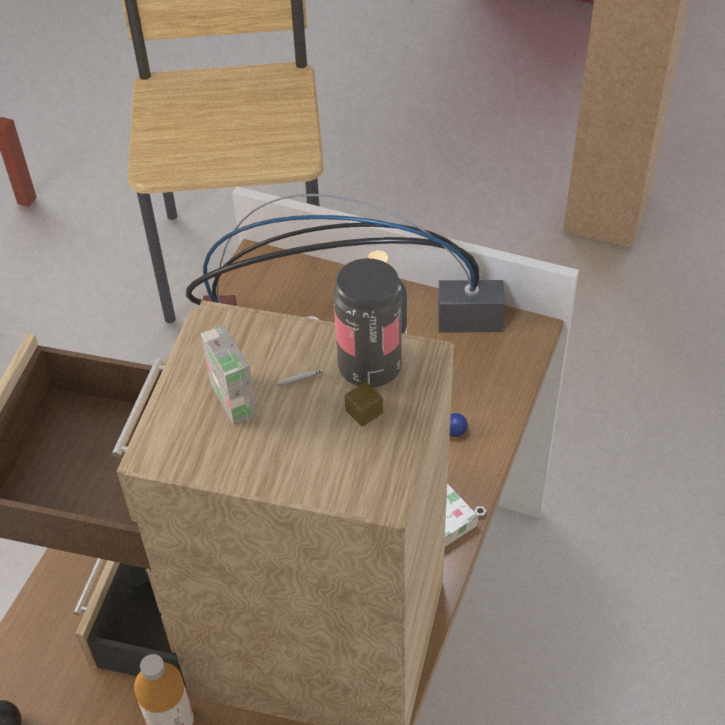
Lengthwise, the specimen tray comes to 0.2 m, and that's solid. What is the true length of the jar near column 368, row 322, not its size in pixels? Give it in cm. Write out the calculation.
Distance ≈ 136.5 cm
Endpoints: (367, 258), (367, 382)
Span in pixels = 382 − 258 = 124 px
Focal length ≈ 1230 px
Physical span = distance × span in pixels ÷ focal length = 136.5 × 124 ÷ 1230 = 13.8 cm
